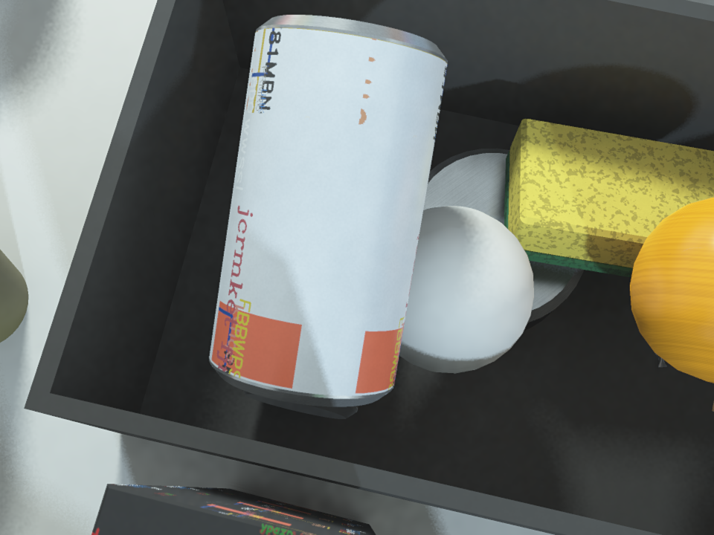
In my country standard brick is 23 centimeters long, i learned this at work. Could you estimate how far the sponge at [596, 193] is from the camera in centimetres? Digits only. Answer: 34.5
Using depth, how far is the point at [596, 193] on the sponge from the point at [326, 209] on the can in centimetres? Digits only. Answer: 13.8
